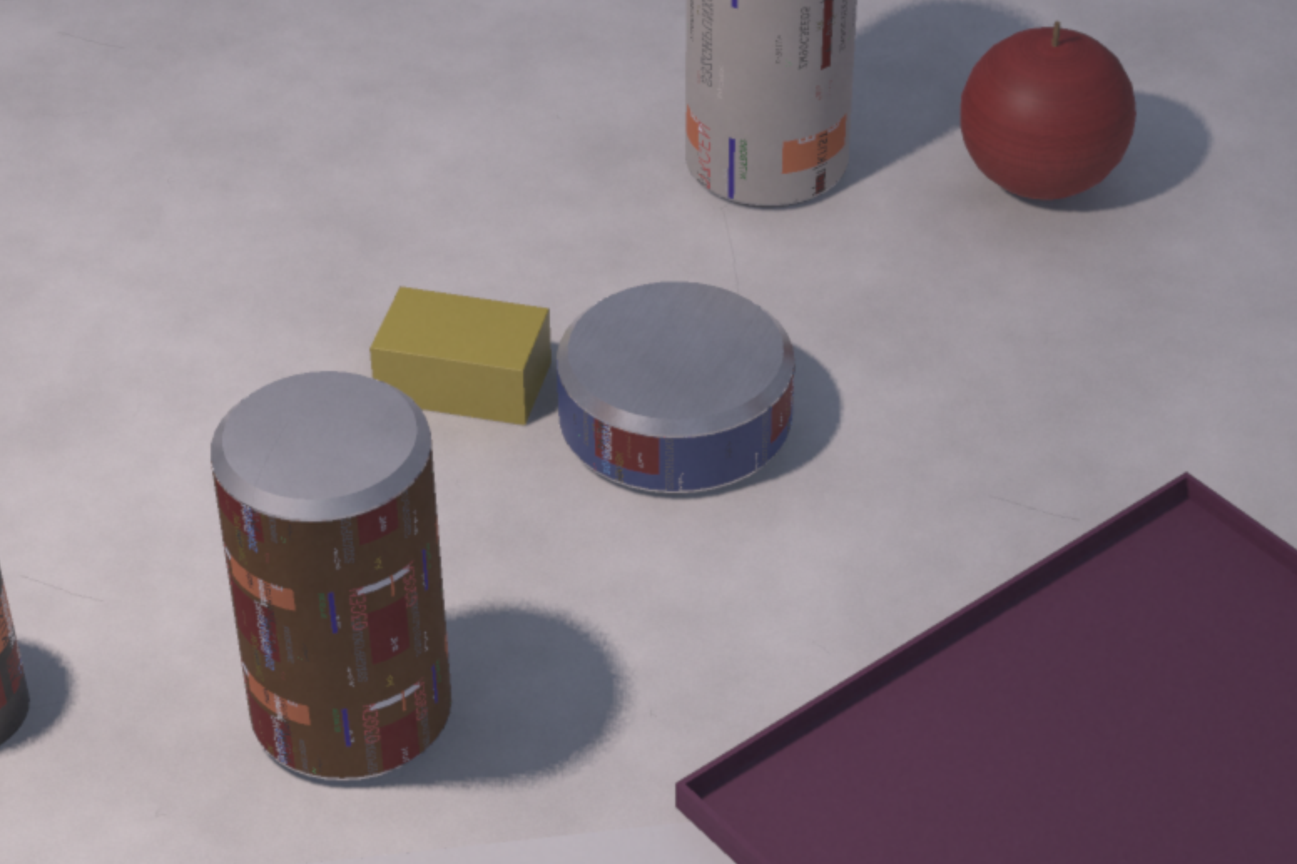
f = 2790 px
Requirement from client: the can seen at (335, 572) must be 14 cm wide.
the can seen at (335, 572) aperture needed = 6.4 cm.
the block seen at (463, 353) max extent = 6.6 cm.
